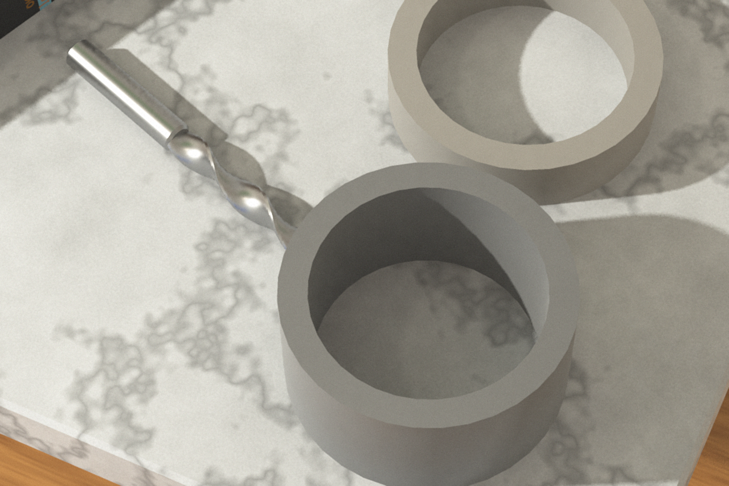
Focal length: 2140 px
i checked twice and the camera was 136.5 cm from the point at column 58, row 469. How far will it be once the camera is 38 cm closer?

98.5 cm

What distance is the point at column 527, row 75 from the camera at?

about 76.9 cm

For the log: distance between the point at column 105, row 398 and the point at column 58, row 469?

about 67.3 cm

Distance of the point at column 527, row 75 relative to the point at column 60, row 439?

about 21.2 cm

